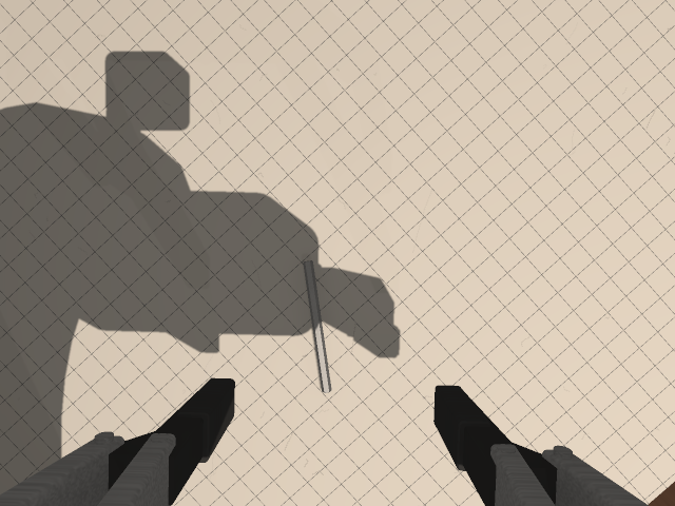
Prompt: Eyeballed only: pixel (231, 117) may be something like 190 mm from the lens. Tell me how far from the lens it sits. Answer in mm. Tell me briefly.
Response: 213 mm from the camera.

